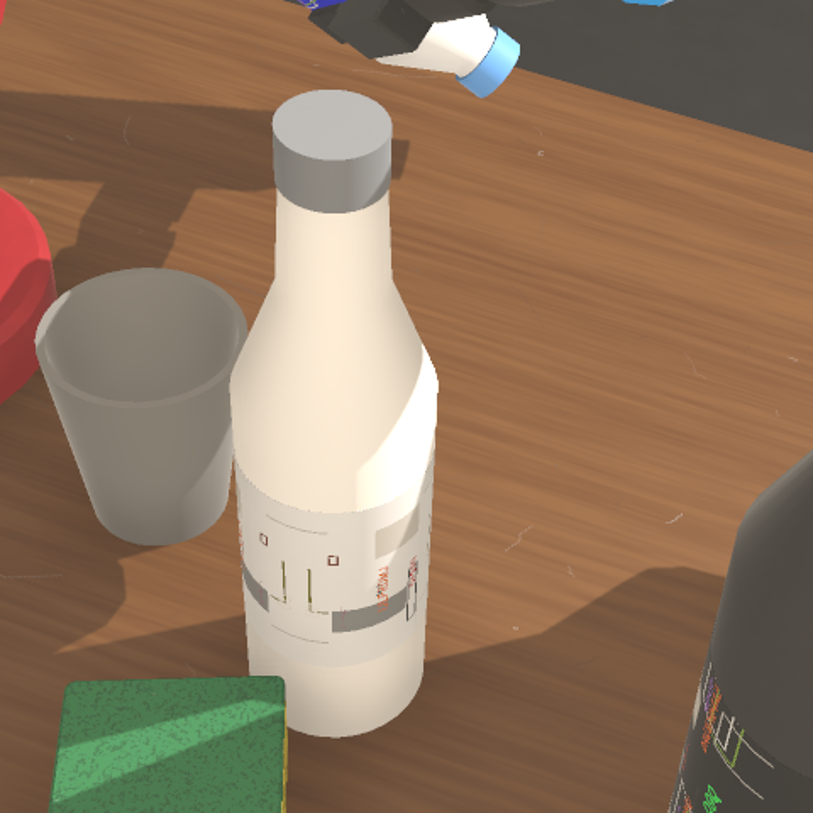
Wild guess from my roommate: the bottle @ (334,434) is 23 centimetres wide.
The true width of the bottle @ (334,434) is 5.7 centimetres.
